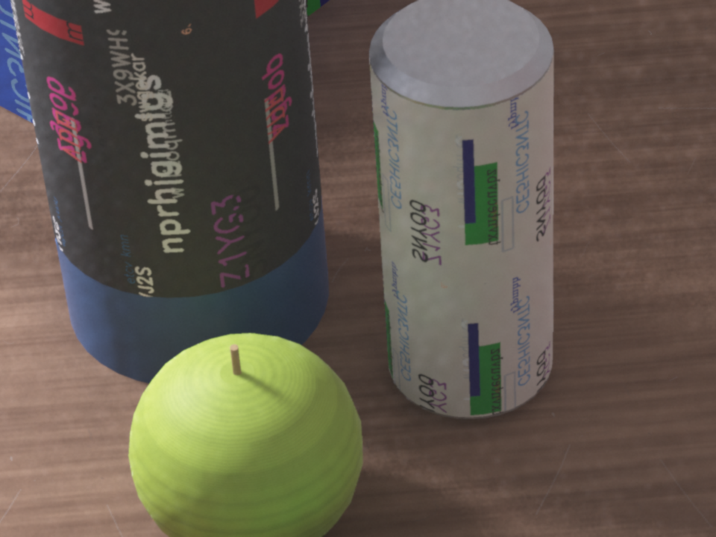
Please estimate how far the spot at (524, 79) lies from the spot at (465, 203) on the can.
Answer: about 4.2 cm
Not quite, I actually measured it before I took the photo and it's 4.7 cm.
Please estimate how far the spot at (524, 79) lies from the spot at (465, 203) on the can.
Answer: 4.7 cm
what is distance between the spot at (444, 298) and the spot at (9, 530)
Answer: about 16.8 cm
